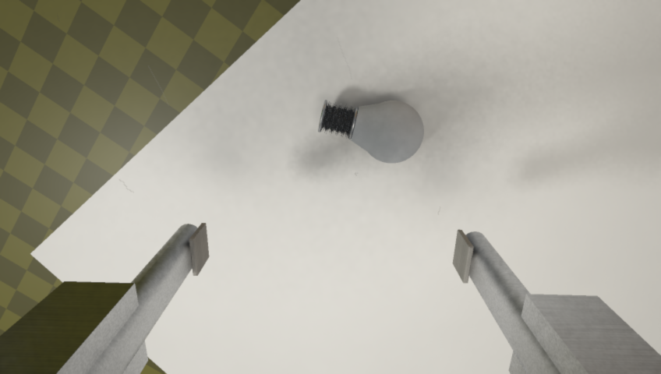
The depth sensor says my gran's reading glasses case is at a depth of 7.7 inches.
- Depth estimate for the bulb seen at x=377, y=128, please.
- approximately 7.1 inches
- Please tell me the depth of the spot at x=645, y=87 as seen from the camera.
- approximately 7.7 inches
